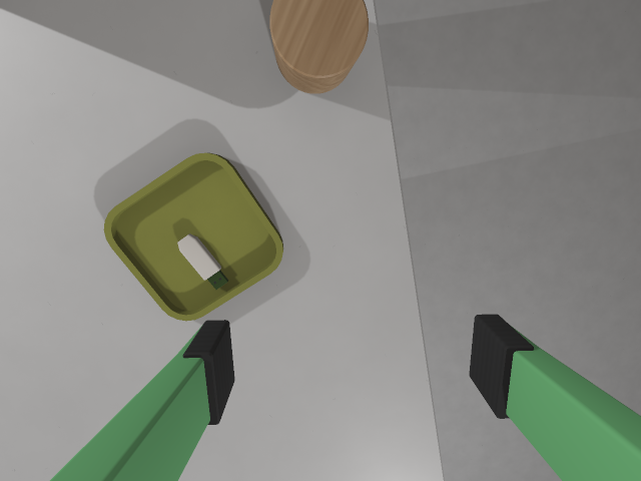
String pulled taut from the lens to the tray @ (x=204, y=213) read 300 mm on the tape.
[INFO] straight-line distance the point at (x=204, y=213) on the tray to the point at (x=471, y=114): 1191 mm
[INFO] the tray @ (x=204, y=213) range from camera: 300 mm
